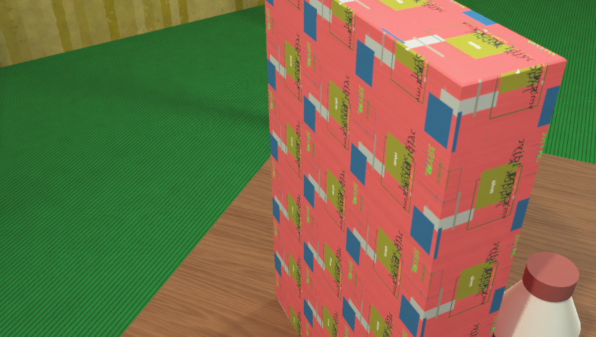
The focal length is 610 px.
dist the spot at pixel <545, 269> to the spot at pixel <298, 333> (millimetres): 212
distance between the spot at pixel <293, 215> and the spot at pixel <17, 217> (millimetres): 1759
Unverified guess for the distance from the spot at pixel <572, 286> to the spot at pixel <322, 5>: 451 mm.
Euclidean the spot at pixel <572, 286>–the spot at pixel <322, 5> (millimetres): 218
